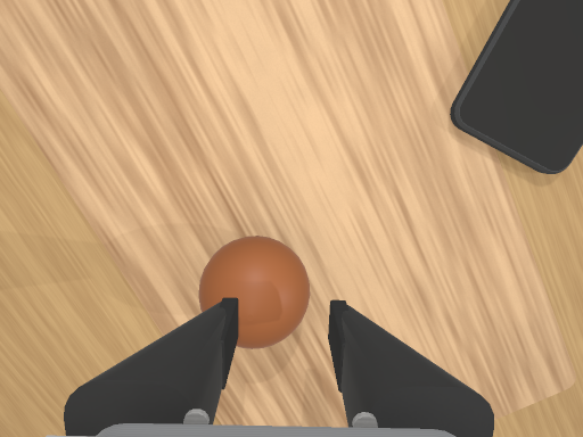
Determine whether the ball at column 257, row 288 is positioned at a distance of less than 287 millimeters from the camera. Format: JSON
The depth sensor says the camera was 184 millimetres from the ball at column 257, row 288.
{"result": true}

